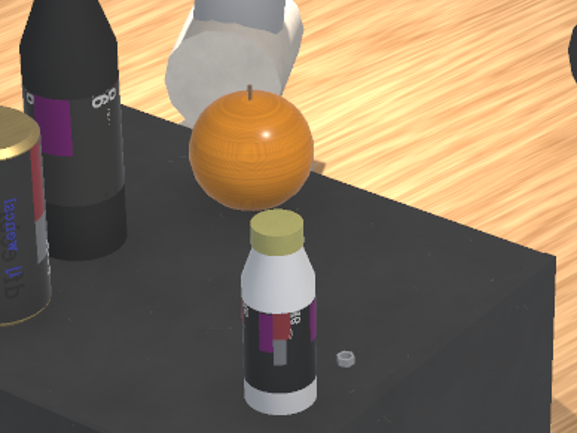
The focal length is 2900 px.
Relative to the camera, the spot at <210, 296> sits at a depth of 179 centimetres.
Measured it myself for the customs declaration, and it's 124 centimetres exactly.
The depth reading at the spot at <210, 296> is 124 centimetres.
